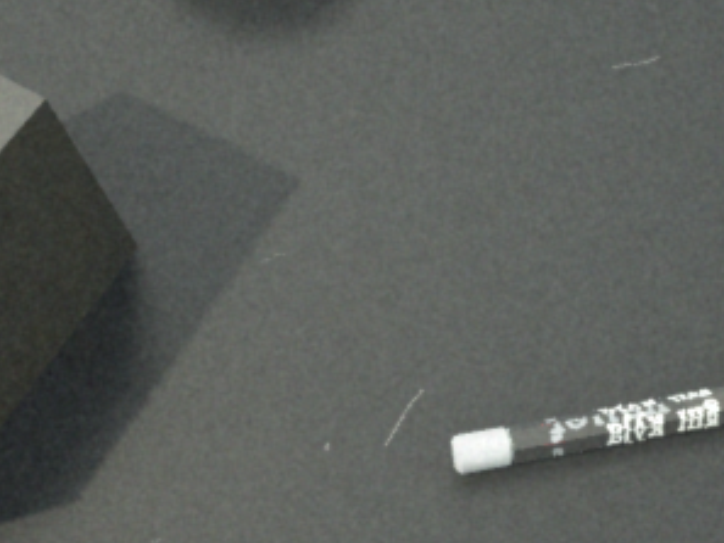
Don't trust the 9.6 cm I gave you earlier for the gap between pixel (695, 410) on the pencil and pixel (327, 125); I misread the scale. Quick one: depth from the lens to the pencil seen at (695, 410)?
approx. 18.2 cm
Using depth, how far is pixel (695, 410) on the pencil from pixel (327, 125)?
approx. 11.3 cm
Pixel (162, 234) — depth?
approx. 21.5 cm
